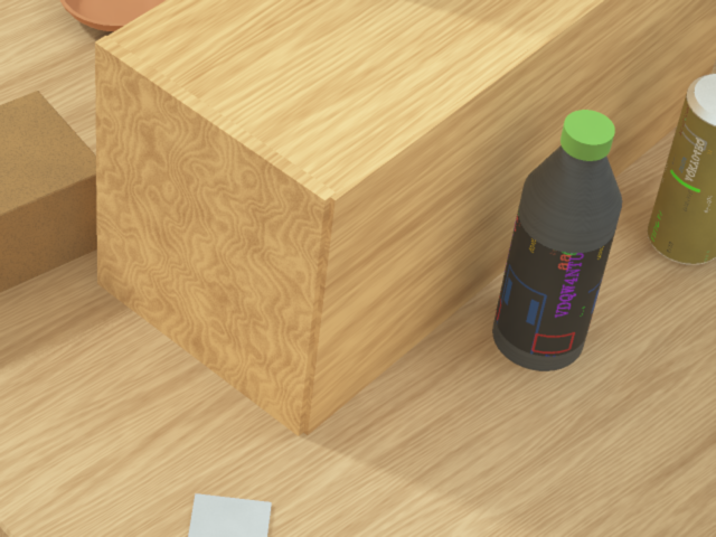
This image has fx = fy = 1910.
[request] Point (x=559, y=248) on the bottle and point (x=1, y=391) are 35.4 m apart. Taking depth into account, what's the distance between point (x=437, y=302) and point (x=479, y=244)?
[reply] 4.6cm.
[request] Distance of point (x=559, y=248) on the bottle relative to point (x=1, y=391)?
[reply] Roughly 35.4cm. The 35.4 m figure must have the wrong number or unit.
